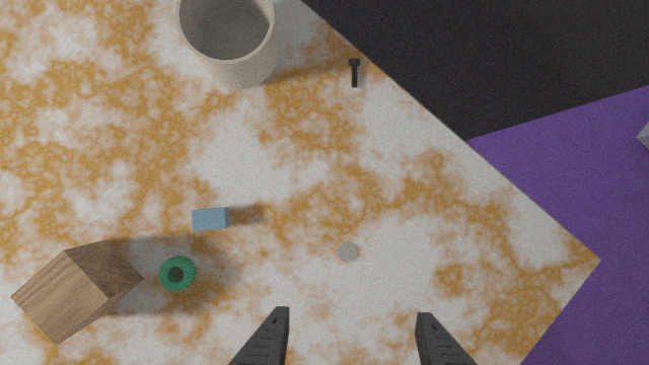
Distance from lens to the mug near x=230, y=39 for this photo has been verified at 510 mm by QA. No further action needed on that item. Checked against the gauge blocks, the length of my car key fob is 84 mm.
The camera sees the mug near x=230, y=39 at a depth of 510 mm.
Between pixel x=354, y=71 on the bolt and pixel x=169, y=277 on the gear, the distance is 311 mm.
